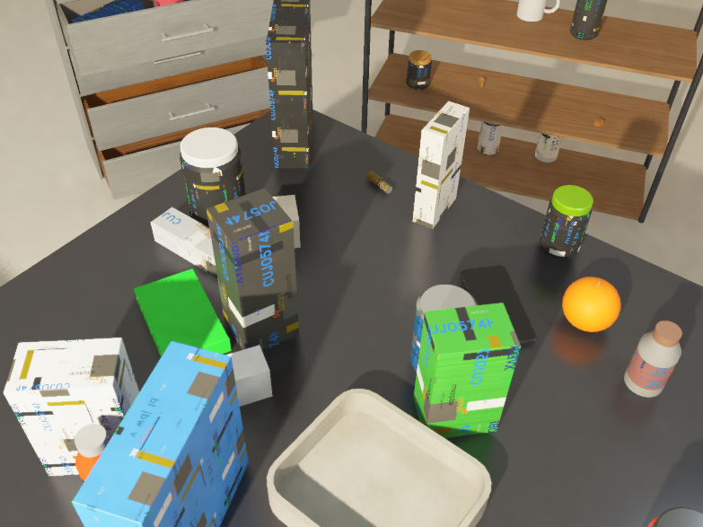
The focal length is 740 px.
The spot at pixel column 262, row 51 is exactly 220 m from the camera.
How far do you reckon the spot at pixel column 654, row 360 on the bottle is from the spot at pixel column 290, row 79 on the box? 64.8cm.
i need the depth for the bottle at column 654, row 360 87.7cm.
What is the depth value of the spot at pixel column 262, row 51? I think there's been a mix-up: it looks like 216cm, not 220 m.
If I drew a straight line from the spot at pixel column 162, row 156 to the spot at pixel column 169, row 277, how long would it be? 117.3cm.
